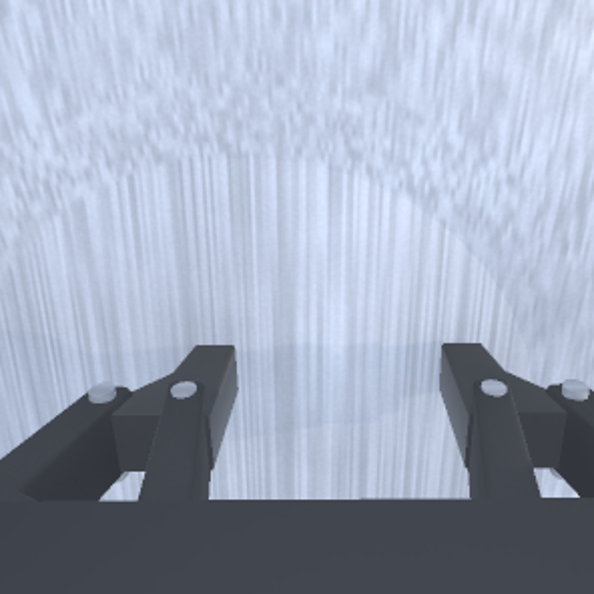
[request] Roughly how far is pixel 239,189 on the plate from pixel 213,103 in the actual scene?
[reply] 1.8 centimetres.
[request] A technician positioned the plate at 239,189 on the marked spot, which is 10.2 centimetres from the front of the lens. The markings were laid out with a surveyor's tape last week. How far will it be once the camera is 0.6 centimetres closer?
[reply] 9.6 centimetres.
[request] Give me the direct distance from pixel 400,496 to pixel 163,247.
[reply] 8.2 centimetres.
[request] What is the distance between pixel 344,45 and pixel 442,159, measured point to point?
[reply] 2.8 centimetres.
